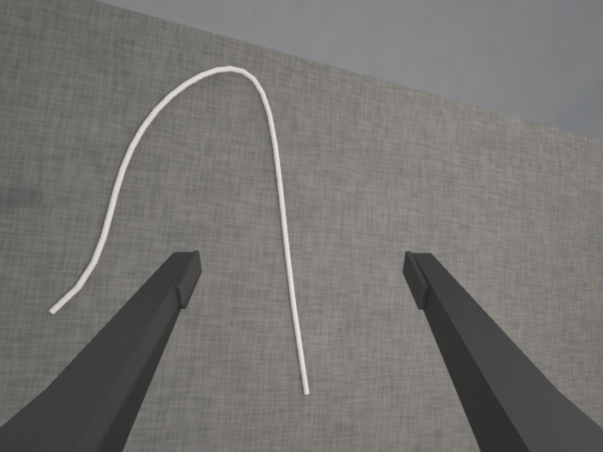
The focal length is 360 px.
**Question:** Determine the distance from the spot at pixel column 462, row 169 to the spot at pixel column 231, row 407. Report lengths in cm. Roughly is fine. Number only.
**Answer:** 32

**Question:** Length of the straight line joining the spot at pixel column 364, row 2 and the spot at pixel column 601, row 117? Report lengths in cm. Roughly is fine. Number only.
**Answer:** 121

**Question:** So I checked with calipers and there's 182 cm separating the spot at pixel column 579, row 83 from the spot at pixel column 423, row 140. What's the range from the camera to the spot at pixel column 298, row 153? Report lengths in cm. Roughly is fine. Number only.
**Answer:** 34

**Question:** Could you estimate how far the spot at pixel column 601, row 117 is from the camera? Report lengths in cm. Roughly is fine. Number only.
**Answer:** 169

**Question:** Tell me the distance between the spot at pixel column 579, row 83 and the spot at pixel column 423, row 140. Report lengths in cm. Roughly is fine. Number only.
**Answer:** 182

